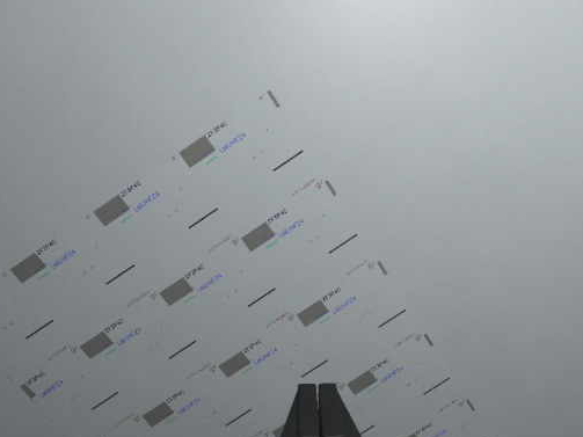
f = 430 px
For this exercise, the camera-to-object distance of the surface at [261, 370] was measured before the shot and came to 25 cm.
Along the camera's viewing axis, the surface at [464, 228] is 24 cm out.
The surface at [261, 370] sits 25 cm from the camera.
